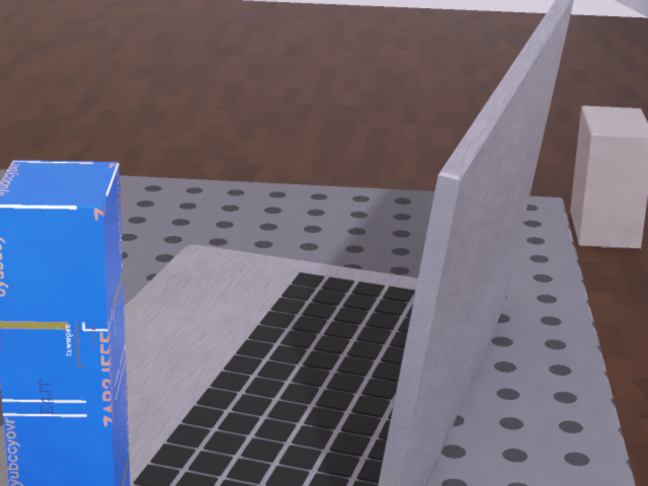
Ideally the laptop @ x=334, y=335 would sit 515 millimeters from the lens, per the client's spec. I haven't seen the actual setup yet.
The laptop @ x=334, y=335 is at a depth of 753 millimeters.
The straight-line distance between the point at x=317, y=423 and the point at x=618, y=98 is 3512 millimeters.
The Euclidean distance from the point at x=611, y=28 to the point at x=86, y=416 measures 4522 millimeters.
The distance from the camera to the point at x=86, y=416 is 494 millimeters.
